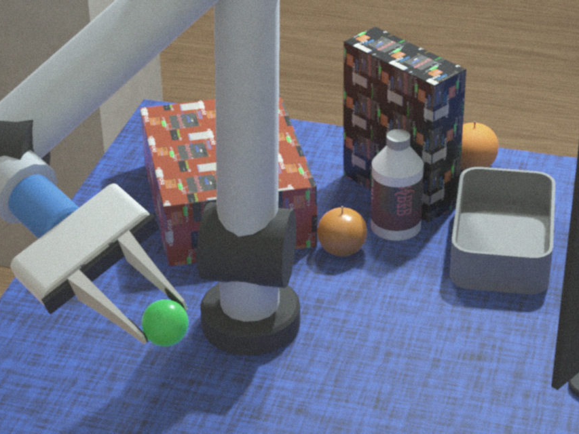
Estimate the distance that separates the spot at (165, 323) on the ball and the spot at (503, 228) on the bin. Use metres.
About 0.73m.
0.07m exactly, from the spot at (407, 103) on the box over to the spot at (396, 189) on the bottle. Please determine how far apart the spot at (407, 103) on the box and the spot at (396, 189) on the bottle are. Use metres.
0.07m.
